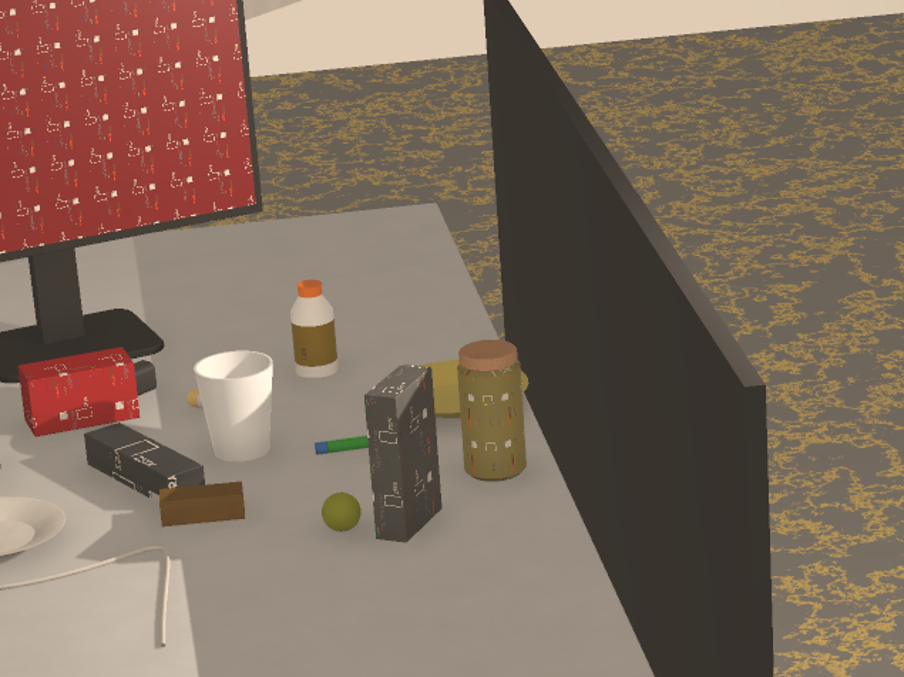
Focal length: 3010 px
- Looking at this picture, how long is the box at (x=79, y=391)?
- 0.14 m
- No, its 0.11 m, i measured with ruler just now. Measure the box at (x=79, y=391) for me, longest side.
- 0.11 m
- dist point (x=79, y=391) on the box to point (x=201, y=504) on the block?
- 0.28 m
